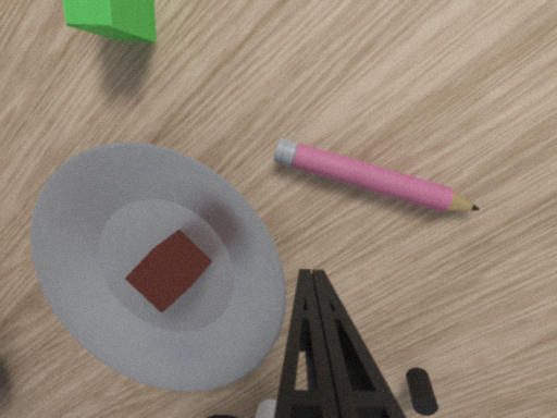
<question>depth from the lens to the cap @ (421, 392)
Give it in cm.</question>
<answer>22.5 cm</answer>
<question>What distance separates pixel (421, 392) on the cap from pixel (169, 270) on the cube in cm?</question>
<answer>19.8 cm</answer>
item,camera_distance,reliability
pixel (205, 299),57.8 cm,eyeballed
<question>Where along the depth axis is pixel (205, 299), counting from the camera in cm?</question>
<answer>26.2 cm</answer>
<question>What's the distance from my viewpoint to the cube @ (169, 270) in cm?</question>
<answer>21.4 cm</answer>
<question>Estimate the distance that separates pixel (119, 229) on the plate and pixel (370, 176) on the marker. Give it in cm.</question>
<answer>20 cm</answer>
